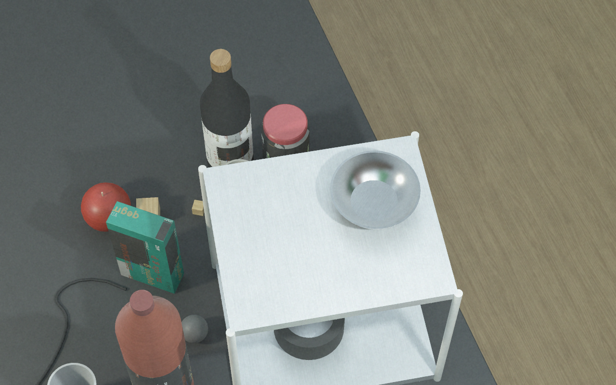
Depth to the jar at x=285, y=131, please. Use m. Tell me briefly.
Measured from the camera, the jar at x=285, y=131 is 1.97 metres away.
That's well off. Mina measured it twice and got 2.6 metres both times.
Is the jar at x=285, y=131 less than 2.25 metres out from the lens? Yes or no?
No
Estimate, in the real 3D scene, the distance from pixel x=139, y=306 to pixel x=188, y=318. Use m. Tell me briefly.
Taking depth into account, pixel x=139, y=306 and pixel x=188, y=318 are 0.39 metres apart.
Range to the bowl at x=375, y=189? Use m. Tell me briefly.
In camera coordinates, the bowl at x=375, y=189 has a depth of 2.23 metres.
